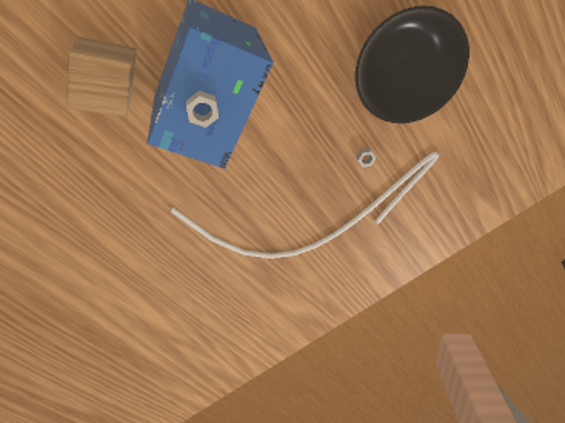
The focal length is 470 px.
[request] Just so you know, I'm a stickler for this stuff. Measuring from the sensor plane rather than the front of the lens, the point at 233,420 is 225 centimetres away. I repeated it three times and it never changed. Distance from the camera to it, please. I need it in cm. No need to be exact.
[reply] 225 centimetres
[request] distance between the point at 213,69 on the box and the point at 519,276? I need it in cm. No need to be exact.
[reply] ~203 centimetres
